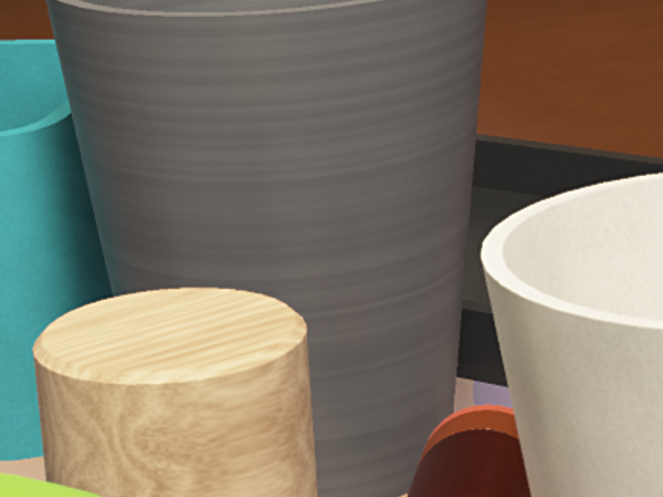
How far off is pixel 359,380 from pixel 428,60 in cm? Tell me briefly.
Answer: Roughly 6.3 centimetres.
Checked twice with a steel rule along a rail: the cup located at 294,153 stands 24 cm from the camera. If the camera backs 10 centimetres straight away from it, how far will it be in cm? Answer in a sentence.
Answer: That would be 34 centimetres.
